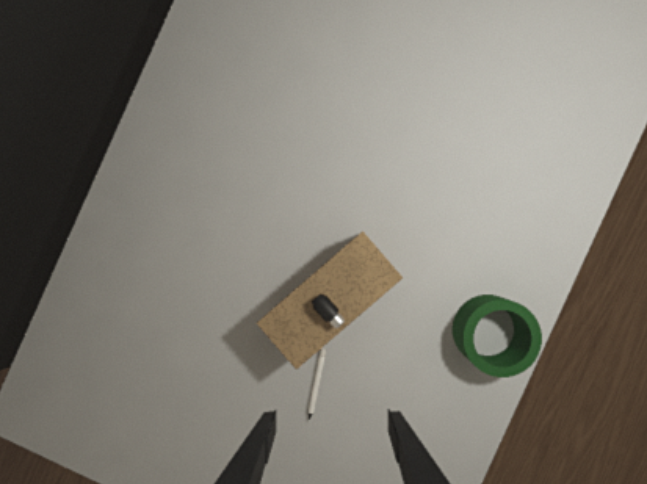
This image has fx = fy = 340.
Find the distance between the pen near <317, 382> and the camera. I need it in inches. 19.5
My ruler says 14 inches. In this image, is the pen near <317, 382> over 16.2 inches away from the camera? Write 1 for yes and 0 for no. 0
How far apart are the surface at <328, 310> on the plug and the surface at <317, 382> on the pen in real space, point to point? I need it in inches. 4.4
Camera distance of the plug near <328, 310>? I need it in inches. 11.3
